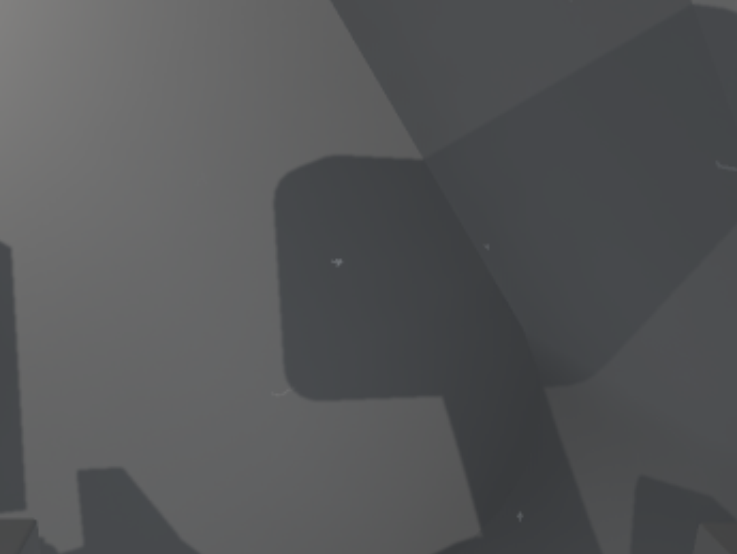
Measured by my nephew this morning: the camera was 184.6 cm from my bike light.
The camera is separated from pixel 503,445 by 13.1 cm.
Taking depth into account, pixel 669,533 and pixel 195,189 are 7.6 cm apart.
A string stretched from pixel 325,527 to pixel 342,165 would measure 5.6 cm.
